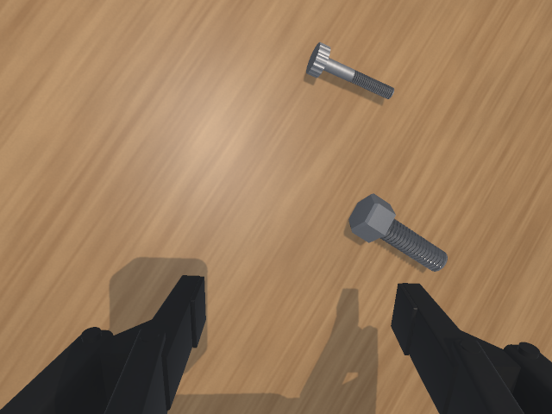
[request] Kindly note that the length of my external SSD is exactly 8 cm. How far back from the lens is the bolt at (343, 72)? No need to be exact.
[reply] 16 cm
